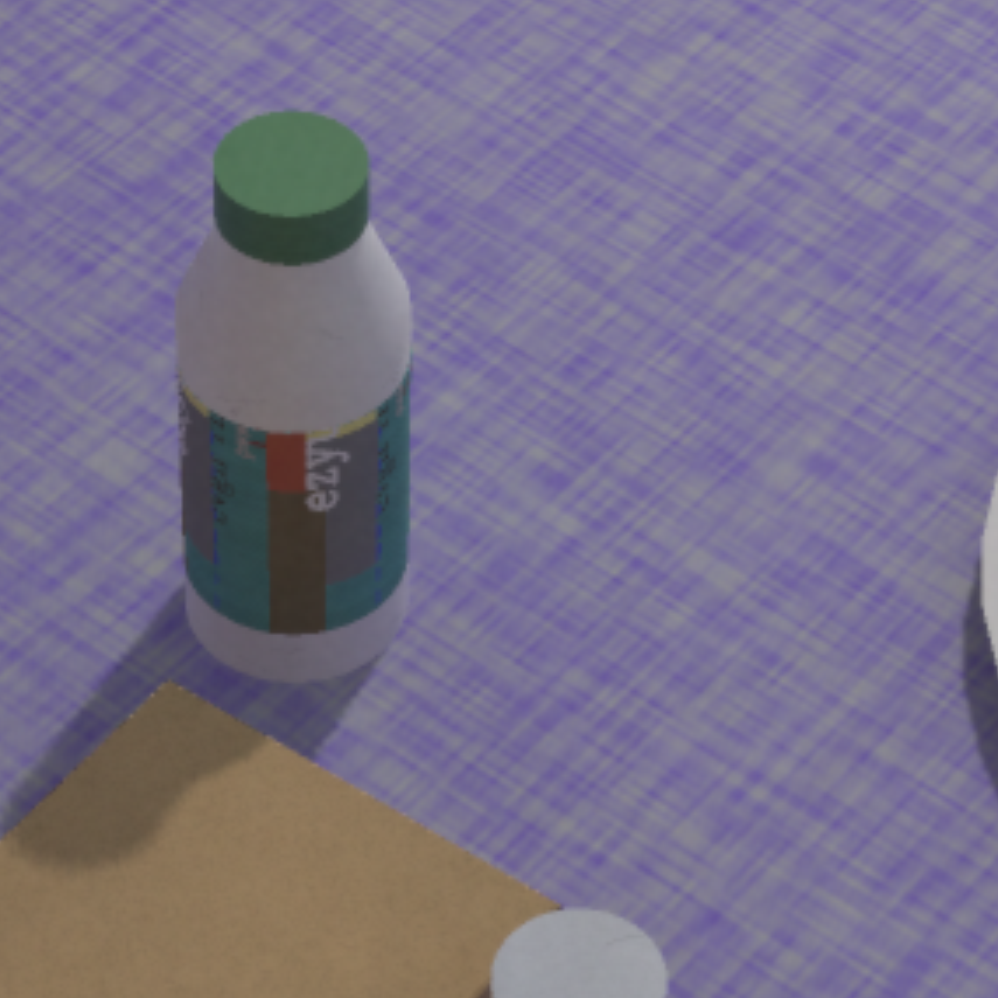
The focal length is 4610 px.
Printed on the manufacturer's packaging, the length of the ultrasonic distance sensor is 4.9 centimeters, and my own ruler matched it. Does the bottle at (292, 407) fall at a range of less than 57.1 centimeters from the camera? No.
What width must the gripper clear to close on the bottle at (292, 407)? Looks like 4.5 centimeters.
